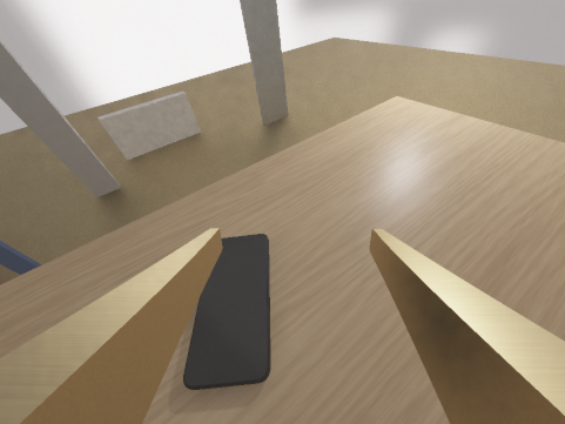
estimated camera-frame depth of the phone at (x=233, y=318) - 221 millimeters.
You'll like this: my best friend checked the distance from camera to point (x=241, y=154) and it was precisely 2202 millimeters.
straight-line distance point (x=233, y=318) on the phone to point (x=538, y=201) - 416 millimeters.
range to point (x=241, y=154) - 2202 millimeters.
